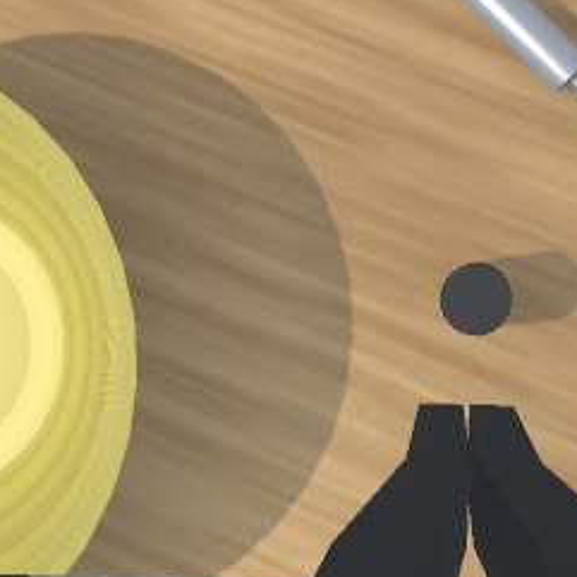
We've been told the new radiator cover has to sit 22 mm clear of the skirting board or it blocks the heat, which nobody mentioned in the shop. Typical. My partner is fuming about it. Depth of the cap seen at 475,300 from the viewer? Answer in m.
That's 0.212 meters.
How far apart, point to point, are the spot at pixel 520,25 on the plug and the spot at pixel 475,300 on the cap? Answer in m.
I get 0.06 meters.
